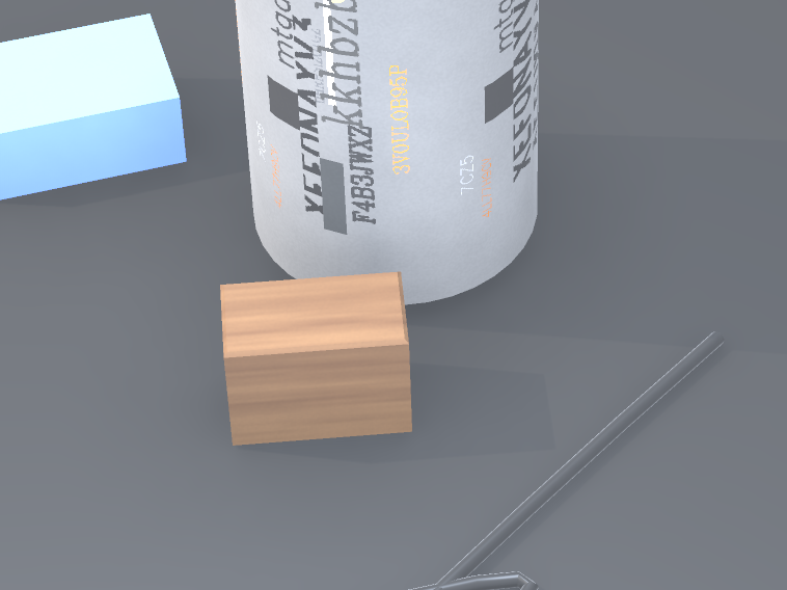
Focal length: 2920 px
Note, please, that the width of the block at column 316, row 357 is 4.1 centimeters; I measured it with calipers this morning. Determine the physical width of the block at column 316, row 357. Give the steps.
Real span = 4.1 cm (your figure)
So the width is 4.1 cm.
